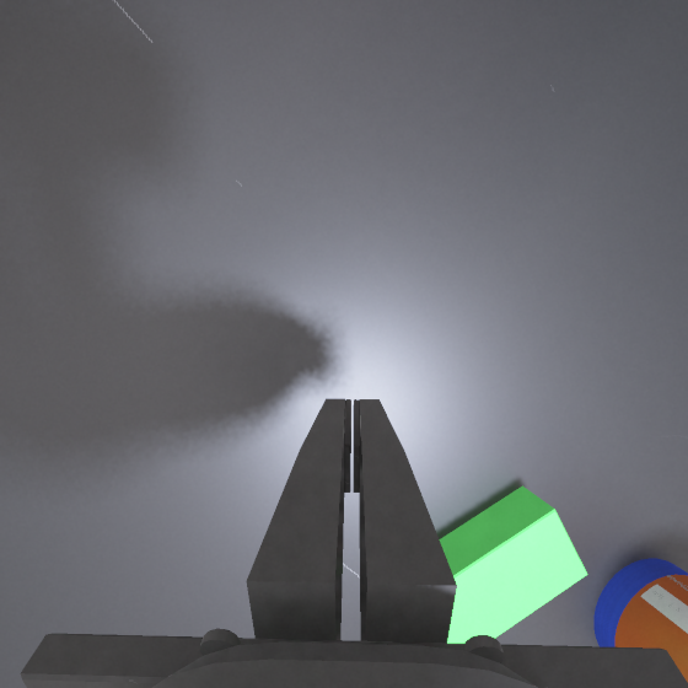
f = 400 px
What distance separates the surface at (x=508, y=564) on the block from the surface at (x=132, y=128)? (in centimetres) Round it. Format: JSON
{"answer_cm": 27}
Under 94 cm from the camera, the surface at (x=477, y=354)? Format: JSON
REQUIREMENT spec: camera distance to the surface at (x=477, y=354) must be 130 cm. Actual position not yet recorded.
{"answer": true}
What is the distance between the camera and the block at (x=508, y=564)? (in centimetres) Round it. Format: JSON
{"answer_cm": 19}
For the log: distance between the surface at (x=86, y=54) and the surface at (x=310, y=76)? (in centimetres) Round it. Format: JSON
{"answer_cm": 10}
